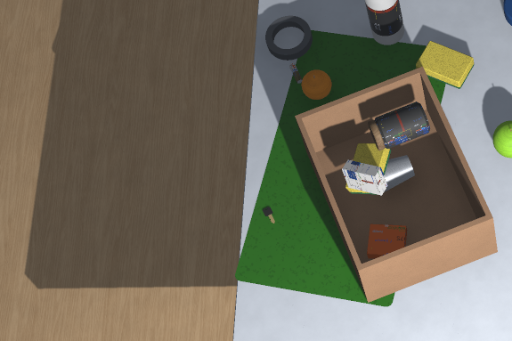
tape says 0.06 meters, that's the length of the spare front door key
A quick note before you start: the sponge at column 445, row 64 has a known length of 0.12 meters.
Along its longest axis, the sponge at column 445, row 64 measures 0.12 meters.
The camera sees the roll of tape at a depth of 4.08 meters.
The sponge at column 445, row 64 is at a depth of 3.98 meters.
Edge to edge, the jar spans 0.07 meters.
